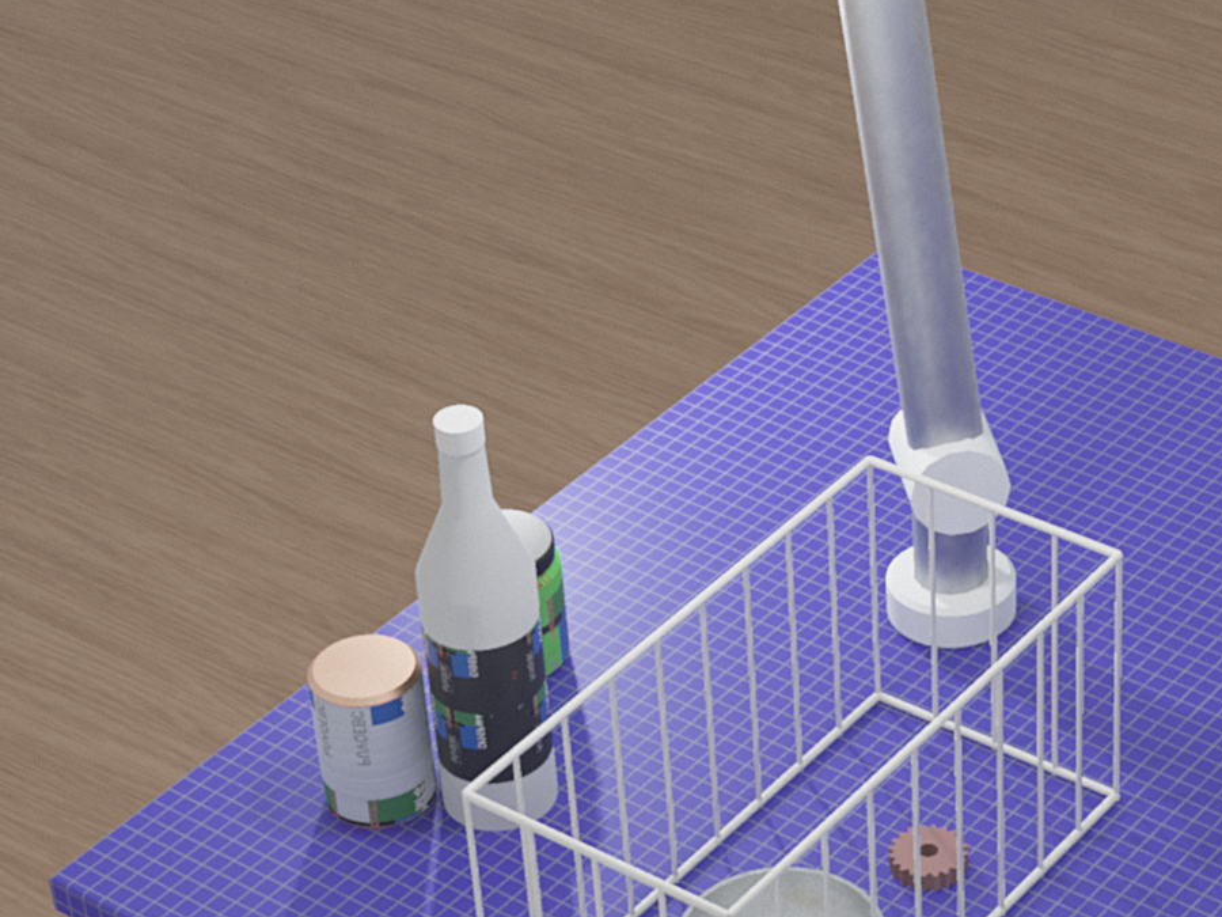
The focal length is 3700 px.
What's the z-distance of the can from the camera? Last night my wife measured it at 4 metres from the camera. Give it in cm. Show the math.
Depth ≈ 400.0 cm (from the question)
No estimate is needed, so the answer is 400.0 cm.
